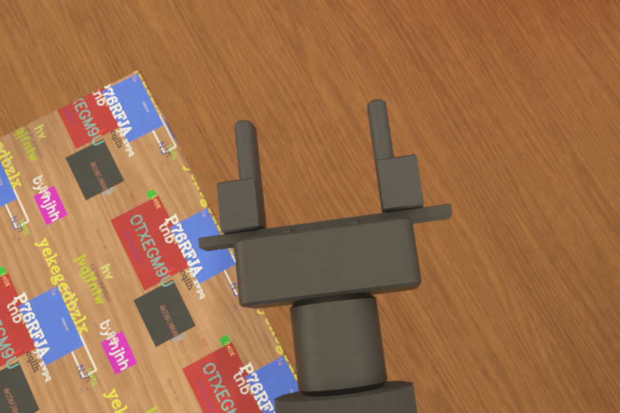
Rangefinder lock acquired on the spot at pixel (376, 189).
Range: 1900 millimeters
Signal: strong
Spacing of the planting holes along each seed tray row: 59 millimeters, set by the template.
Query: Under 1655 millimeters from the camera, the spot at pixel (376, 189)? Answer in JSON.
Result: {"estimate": false}
